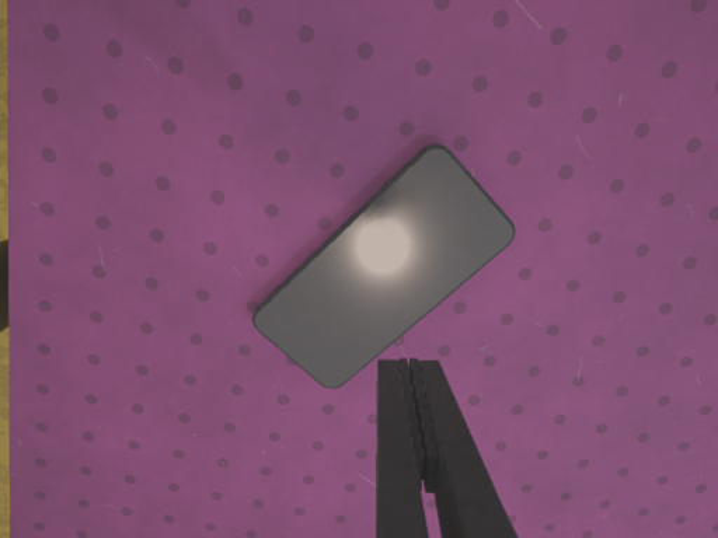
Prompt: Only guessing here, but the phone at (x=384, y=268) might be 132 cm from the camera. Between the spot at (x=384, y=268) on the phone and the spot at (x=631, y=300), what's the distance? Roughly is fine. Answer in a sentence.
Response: Between the spot at (x=384, y=268) on the phone and the spot at (x=631, y=300), the distance is 14 cm.

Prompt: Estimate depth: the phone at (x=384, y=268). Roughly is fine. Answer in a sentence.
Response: Along the camera's viewing axis, the phone at (x=384, y=268) is 23 cm out.

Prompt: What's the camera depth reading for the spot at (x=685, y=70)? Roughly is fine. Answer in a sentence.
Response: Along the camera's viewing axis, the spot at (x=685, y=70) is 21 cm out.

